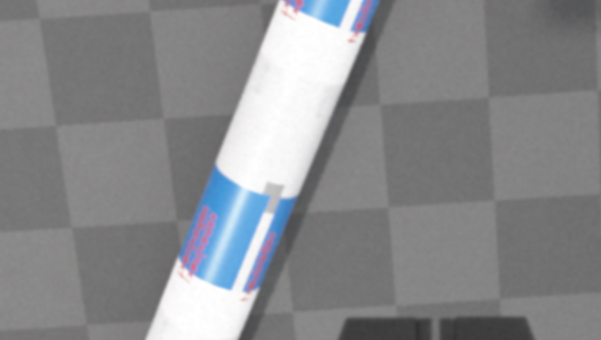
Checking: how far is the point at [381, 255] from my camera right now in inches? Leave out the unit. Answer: 9.3
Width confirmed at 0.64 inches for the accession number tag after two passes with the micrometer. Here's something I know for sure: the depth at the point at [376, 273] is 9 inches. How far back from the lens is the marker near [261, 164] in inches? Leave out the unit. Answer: 8.2
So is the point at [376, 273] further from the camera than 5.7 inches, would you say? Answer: Yes.
